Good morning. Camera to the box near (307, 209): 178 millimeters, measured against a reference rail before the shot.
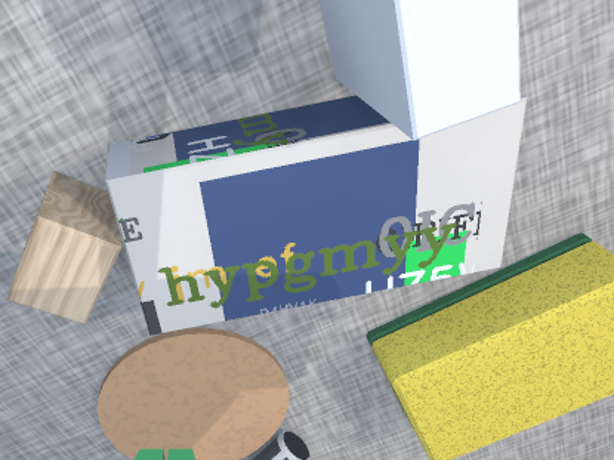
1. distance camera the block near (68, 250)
158 millimeters.
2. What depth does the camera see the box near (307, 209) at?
178 millimeters.
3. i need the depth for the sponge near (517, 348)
233 millimeters.
